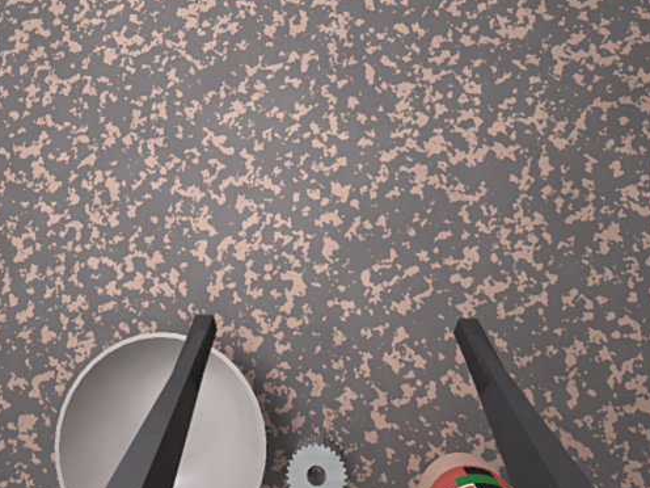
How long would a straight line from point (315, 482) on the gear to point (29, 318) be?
~0.259 meters

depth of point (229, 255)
Close to 0.246 meters.

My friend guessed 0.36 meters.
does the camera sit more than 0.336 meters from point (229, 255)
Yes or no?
No.

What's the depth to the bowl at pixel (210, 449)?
0.23 meters from the camera.

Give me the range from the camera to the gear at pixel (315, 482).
The depth is 0.221 meters.

